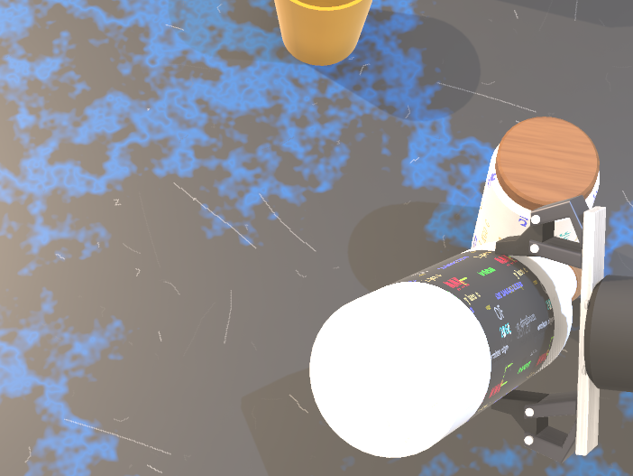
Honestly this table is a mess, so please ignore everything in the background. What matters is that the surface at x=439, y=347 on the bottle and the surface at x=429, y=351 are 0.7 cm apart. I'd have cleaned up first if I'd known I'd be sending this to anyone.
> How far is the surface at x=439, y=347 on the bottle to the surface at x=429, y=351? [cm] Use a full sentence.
The straight-line distance between the surface at x=439, y=347 on the bottle and the surface at x=429, y=351 is 0.7 cm.
